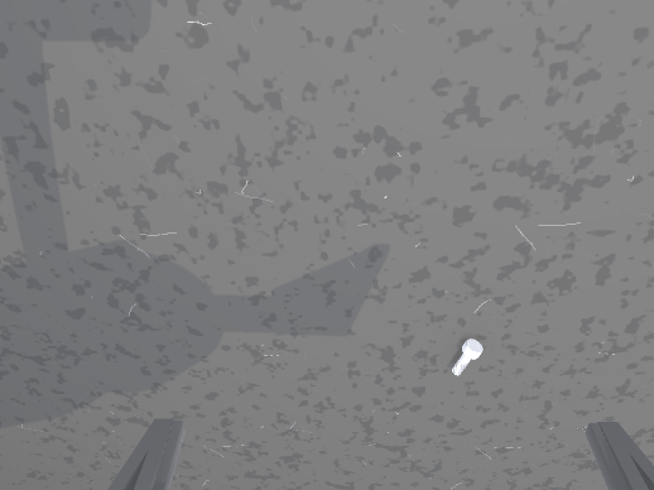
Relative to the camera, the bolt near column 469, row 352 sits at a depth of 27 cm.
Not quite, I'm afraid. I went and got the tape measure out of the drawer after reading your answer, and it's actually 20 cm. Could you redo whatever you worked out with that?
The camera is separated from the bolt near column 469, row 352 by 20 cm.
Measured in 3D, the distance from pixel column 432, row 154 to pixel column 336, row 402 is 12.7 cm.
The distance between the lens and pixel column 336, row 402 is 23.5 cm.
